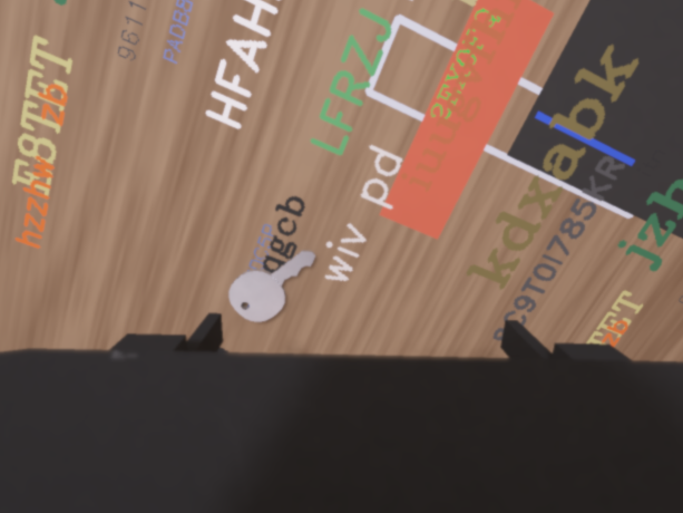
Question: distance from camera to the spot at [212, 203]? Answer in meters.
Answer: The z-distance from the camera to the spot at [212, 203] is 0.157 metres.

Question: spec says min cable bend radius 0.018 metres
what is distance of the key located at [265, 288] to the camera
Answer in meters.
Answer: The camera is separated from the key located at [265, 288] by 0.167 metres.

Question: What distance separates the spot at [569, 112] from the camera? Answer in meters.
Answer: The spot at [569, 112] is at a depth of 0.149 metres.

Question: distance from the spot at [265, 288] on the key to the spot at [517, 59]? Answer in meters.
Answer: In the real scene, the spot at [265, 288] on the key and the spot at [517, 59] are separated by 0.141 metres, point to point.

